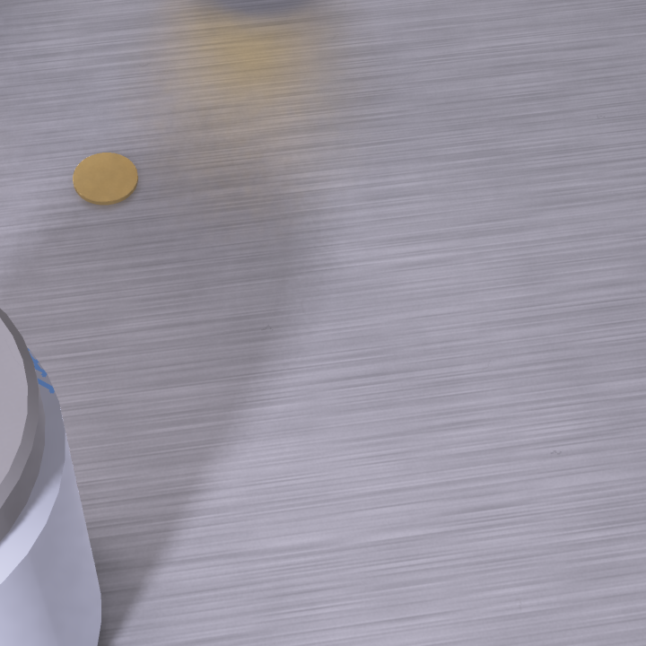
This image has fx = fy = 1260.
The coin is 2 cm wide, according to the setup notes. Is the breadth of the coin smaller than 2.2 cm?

Yes

